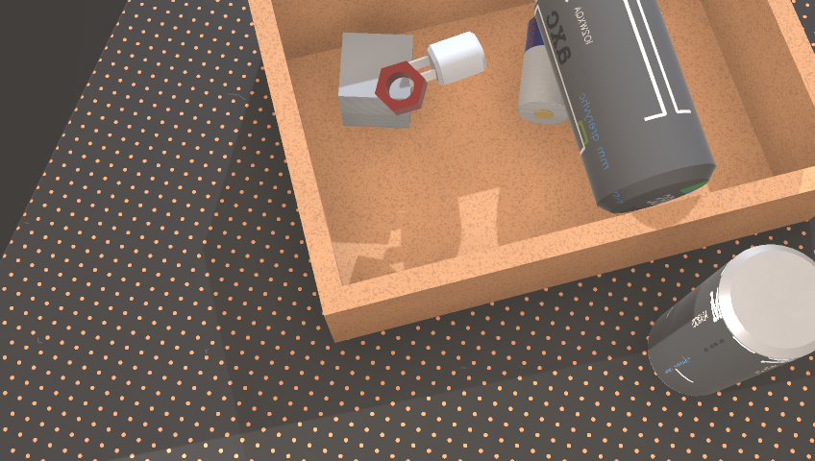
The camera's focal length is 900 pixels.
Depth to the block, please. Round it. 54 centimeters.
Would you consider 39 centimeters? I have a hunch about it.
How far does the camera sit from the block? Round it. 54 centimeters.
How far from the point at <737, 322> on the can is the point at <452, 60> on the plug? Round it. 22 centimeters.
